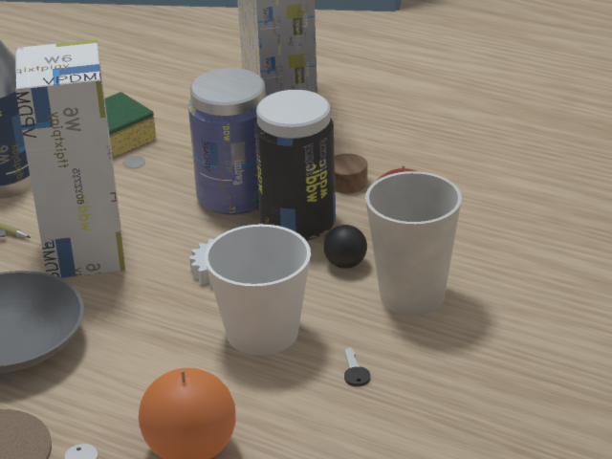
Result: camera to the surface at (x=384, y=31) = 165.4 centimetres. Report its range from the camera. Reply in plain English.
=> The depth at the surface at (x=384, y=31) is 165.4 centimetres.
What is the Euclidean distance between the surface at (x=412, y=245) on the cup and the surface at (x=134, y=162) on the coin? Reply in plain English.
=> Straight-line distance, the surface at (x=412, y=245) on the cup to the surface at (x=134, y=162) on the coin: 38.2 centimetres.
